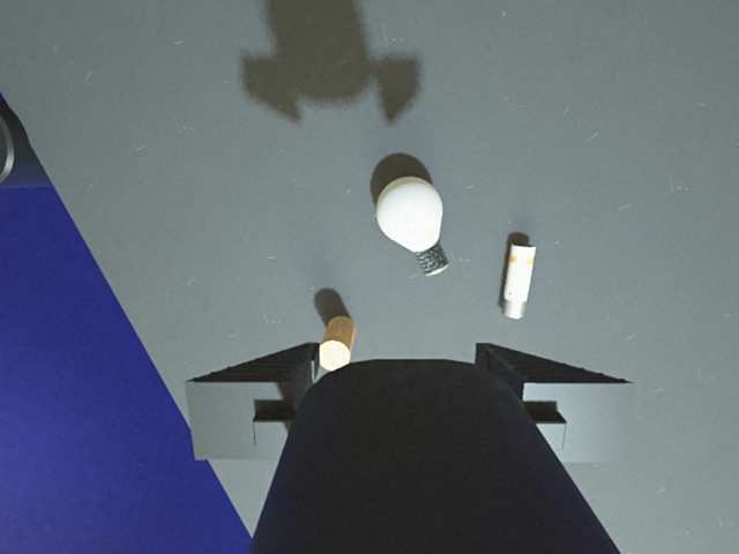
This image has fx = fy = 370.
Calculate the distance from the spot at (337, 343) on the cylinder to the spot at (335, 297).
It comes to 2.6 in.
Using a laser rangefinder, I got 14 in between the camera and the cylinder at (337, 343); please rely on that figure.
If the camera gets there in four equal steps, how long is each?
That comes to 3.5 in.
